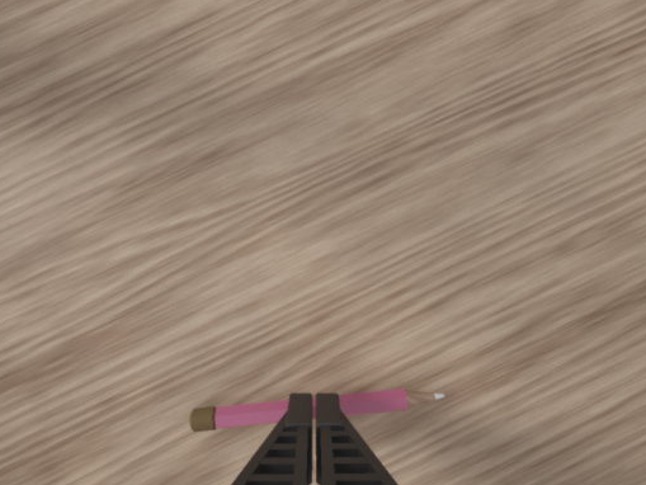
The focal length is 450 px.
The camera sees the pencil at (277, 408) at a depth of 17cm.
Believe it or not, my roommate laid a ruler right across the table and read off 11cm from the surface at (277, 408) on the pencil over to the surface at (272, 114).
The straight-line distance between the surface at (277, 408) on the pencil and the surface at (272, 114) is 11cm.
